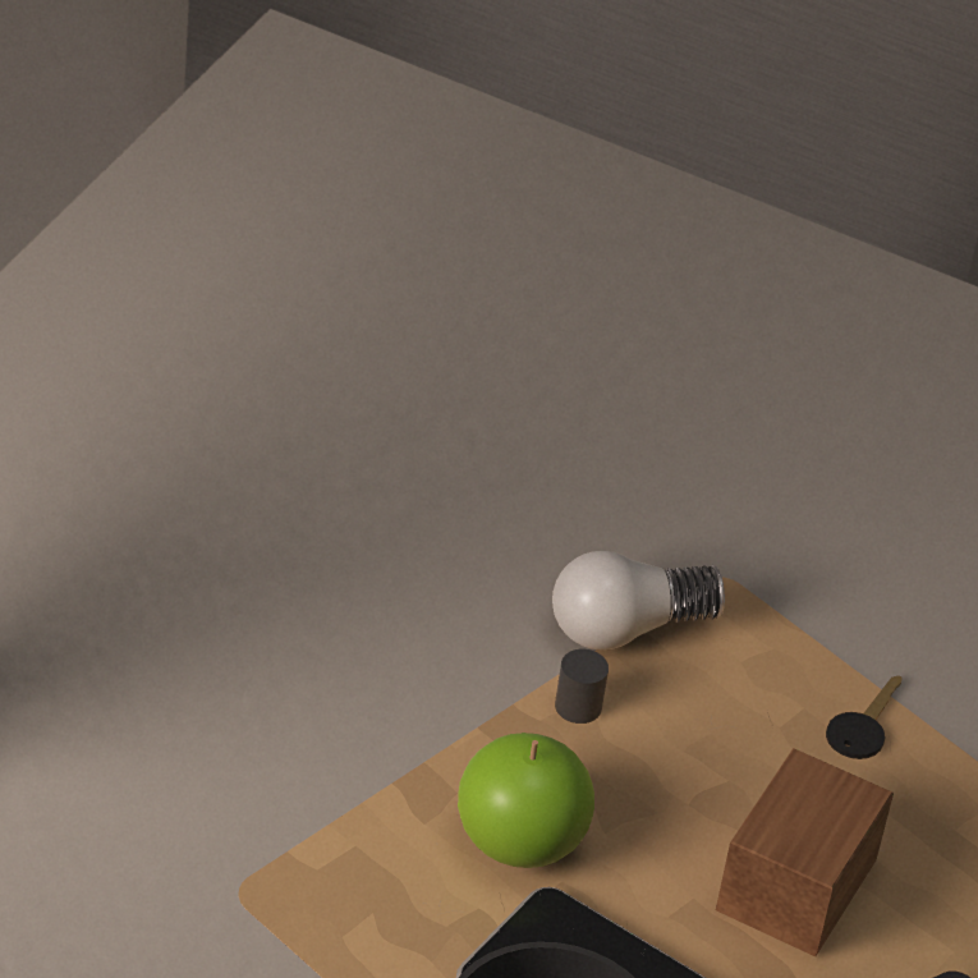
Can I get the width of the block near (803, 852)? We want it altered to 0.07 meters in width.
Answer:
0.06 meters.
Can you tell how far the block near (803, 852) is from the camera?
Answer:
1.59 meters.
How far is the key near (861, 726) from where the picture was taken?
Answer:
1.7 meters.
